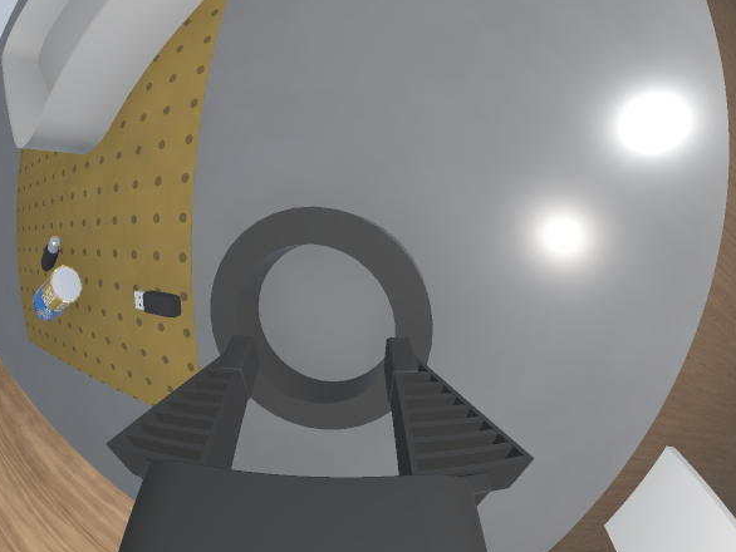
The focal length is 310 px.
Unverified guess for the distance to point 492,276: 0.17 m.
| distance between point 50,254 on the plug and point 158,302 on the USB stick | 0.162 m |
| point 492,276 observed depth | 0.144 m |
